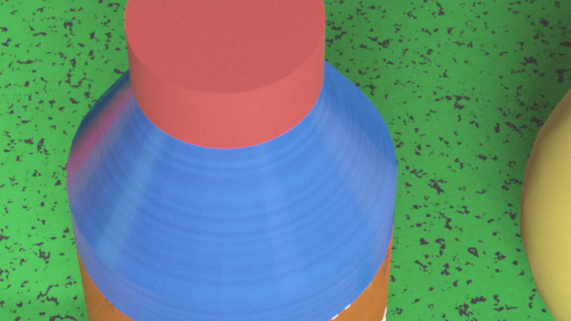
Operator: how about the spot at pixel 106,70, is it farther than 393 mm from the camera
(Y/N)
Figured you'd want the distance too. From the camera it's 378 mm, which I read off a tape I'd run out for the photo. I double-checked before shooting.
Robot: N
